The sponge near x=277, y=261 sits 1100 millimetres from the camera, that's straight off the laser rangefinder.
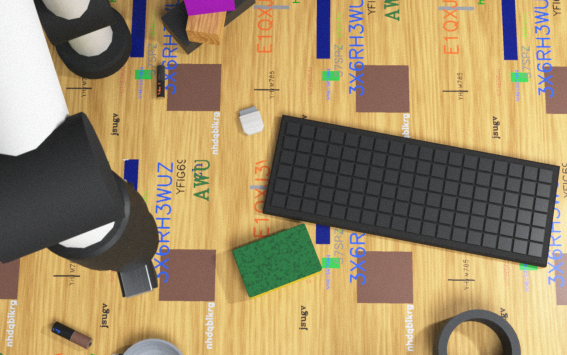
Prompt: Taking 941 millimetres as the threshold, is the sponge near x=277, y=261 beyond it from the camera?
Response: Yes.

